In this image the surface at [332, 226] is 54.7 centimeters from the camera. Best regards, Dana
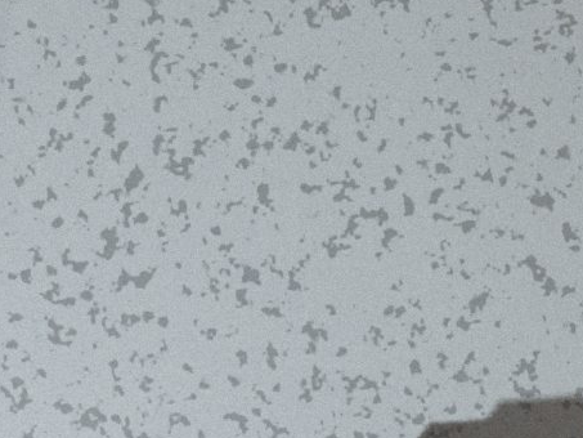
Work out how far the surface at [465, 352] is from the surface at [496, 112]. 8.2 centimeters
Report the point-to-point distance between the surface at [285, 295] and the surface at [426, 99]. 8.3 centimeters
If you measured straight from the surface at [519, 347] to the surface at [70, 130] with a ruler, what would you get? 16.8 centimeters
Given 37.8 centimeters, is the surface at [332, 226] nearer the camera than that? no
